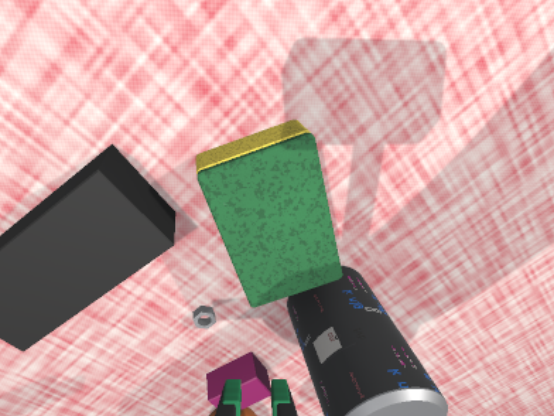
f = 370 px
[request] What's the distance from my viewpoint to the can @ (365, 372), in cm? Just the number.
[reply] 19.2
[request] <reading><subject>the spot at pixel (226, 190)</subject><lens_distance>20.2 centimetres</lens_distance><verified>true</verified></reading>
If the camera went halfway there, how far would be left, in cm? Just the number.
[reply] 10.1
